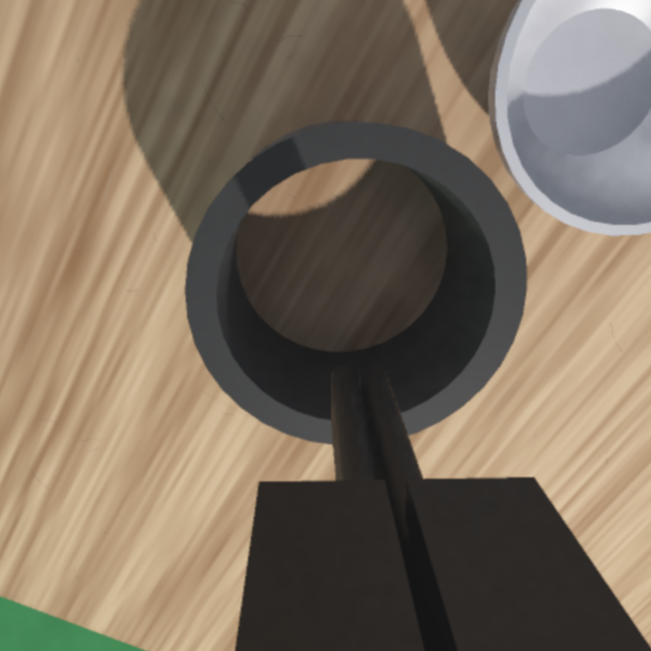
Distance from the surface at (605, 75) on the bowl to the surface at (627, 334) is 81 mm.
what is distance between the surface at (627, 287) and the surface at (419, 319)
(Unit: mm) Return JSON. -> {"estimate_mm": 66}
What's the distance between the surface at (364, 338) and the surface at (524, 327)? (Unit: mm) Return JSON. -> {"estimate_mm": 52}
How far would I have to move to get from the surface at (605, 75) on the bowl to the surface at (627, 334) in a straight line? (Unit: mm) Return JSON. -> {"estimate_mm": 81}
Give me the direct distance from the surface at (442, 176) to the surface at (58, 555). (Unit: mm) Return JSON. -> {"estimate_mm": 197}
